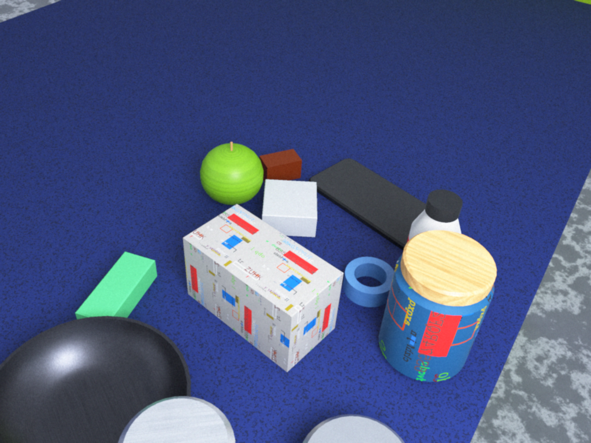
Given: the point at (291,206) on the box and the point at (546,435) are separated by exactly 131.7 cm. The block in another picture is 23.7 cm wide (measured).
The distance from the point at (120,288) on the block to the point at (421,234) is 30.6 cm.
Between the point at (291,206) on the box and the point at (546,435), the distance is 131.7 cm.
